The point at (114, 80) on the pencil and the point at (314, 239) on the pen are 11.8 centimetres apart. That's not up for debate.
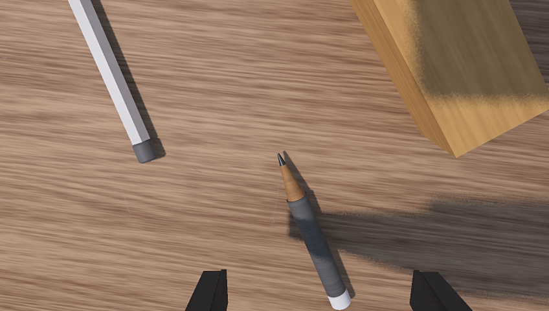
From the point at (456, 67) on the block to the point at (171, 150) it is 12.8 centimetres.
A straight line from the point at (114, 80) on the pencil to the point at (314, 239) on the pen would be 11.8 centimetres long.
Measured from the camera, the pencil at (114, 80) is 15.9 centimetres away.
